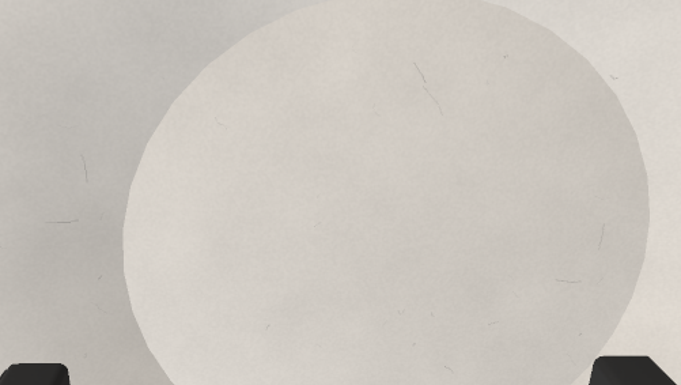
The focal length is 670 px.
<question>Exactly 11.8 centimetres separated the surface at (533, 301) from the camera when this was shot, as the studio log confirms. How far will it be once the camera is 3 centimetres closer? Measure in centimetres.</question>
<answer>That comes to 8.8 centimetres.</answer>
